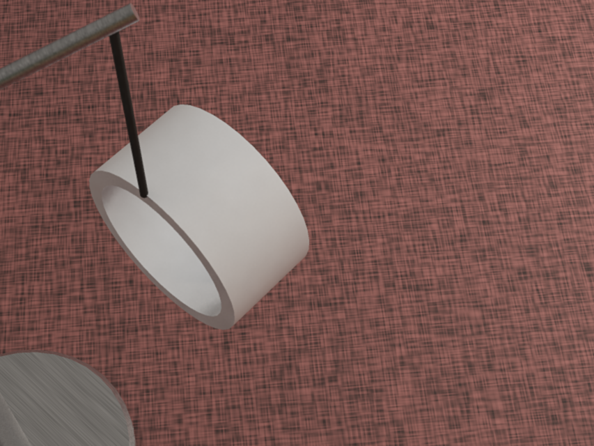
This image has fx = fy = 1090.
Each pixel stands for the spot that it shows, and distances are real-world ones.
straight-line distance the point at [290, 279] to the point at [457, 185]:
138 millimeters.
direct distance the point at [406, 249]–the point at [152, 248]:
252 millimeters.
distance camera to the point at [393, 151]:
770 millimeters.
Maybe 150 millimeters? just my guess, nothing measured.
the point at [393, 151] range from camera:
770 millimeters.
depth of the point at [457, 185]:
757 millimeters.
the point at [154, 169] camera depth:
454 millimeters.
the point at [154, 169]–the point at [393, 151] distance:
342 millimeters.
